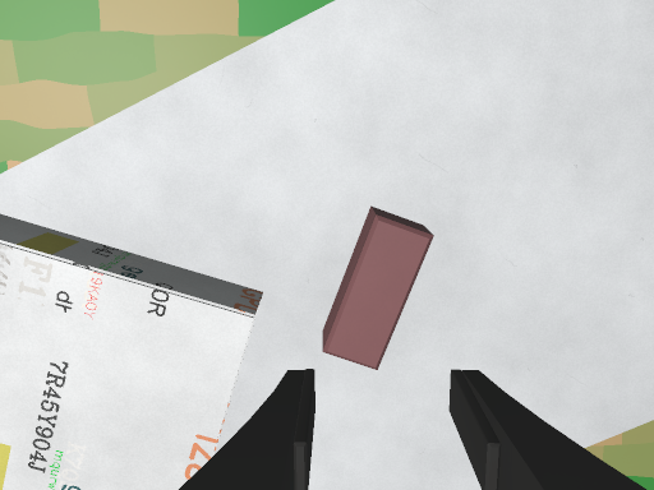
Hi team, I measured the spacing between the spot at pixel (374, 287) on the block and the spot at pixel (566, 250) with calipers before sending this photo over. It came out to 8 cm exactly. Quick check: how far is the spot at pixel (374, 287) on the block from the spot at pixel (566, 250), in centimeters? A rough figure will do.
8 cm
